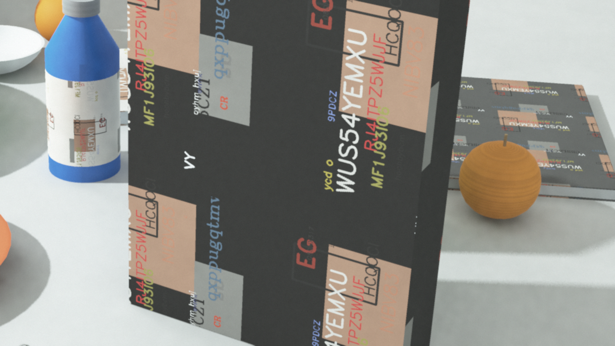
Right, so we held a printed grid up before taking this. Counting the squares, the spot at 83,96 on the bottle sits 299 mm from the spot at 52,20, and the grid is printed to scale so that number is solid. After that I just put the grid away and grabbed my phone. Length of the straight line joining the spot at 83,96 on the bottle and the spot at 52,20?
299 mm

